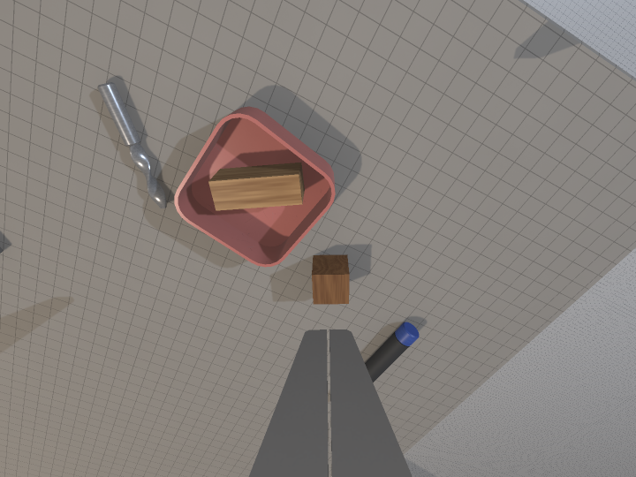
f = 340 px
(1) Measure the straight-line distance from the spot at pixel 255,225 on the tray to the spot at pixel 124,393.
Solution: 10.8 inches
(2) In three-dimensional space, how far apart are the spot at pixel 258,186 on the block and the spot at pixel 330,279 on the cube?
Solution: 3.6 inches
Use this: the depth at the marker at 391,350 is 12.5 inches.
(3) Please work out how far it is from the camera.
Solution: 12.5 inches
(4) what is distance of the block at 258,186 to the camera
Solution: 9 inches
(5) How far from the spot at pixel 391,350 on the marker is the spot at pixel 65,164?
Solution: 12.3 inches
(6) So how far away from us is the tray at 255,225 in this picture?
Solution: 10.8 inches
